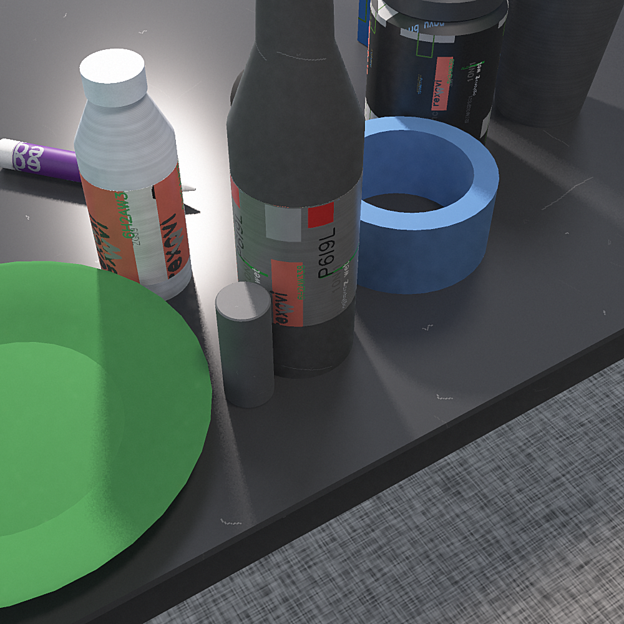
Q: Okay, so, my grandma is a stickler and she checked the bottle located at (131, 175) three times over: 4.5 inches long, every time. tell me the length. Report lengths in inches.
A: 4.5 inches
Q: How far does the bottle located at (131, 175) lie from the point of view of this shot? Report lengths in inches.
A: Roughly 15.9 inches
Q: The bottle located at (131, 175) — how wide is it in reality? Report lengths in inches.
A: Roughly 1.7 inches
